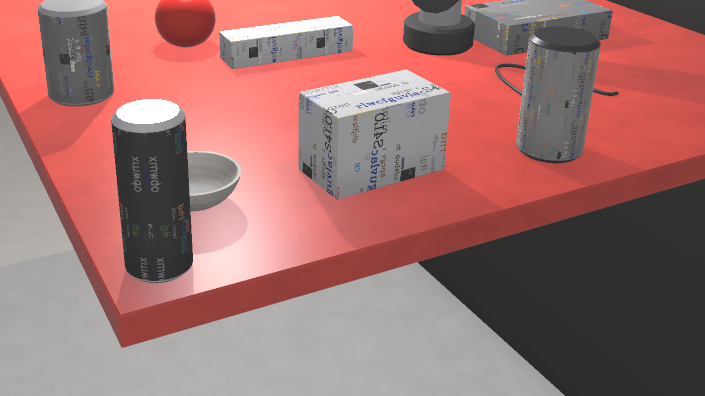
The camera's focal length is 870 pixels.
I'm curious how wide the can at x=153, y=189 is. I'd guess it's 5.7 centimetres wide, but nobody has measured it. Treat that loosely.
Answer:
approx. 5.1 centimetres
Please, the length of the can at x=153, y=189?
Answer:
approx. 13.9 centimetres
